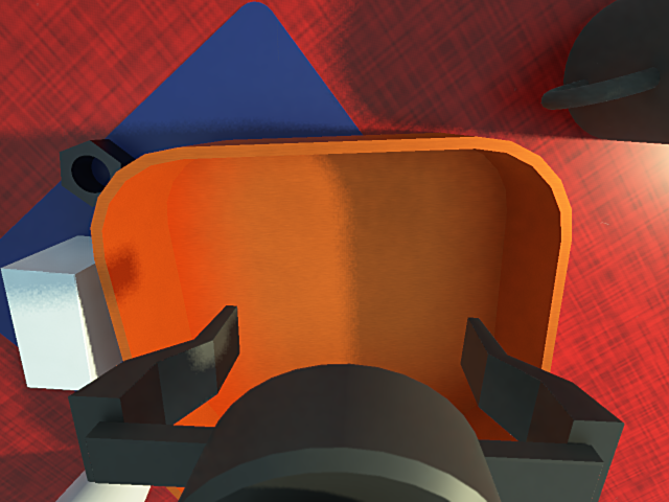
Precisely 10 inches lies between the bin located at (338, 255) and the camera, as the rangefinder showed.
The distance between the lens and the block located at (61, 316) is 8 inches.
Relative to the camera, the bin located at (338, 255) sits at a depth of 10 inches.
